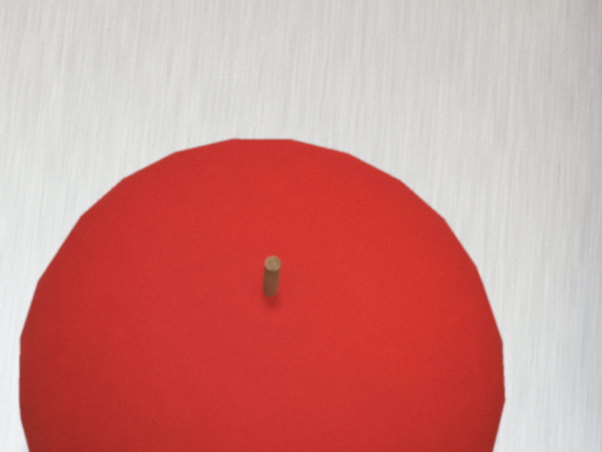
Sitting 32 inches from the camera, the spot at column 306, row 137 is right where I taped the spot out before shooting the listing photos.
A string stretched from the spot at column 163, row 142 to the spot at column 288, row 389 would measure 6 inches.
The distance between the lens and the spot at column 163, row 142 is 32 inches.
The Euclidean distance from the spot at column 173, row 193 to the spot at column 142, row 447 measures 2 inches.
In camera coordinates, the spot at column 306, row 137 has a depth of 32 inches.
